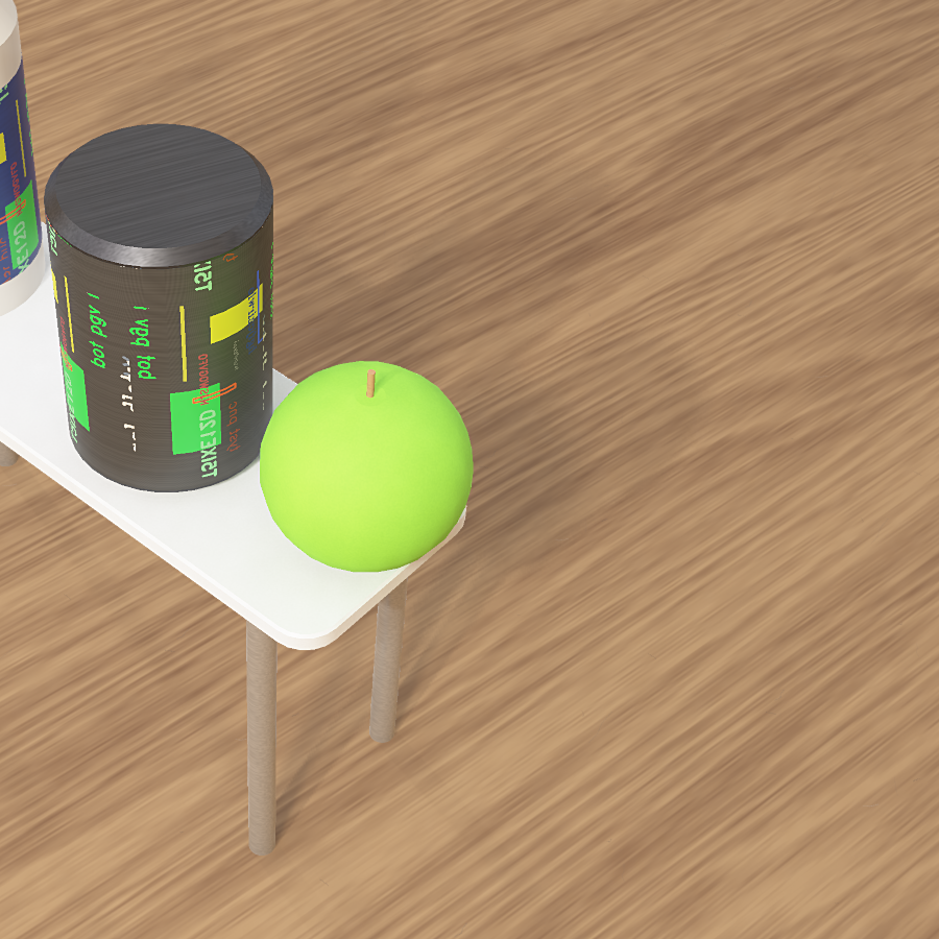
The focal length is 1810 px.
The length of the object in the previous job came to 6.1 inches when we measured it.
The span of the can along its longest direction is 5 inches.
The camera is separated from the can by 22.4 inches.
